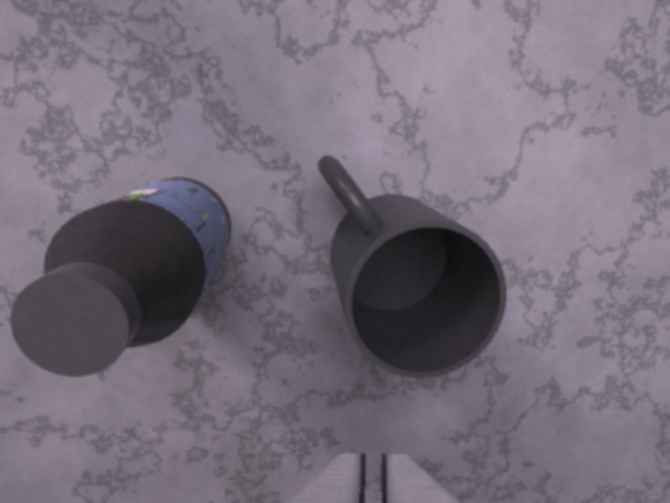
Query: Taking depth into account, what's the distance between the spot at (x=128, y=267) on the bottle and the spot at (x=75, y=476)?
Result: Around 23.5cm.
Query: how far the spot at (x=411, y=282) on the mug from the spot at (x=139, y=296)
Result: It's about 18.8cm.
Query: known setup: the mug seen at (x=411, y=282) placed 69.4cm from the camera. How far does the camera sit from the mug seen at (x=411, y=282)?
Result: 69.4cm.
